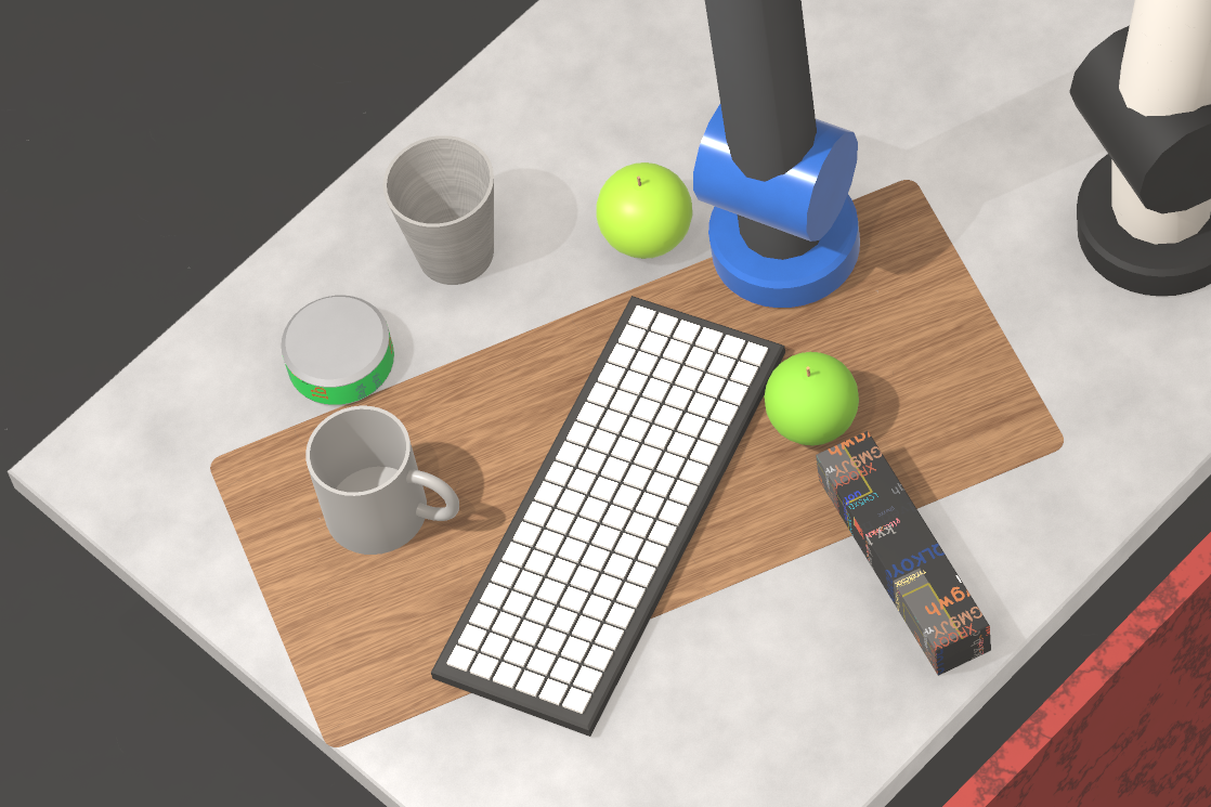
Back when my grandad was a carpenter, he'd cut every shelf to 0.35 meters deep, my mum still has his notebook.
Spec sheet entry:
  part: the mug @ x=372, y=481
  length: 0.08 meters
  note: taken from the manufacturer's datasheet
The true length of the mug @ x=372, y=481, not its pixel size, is 0.08 meters.
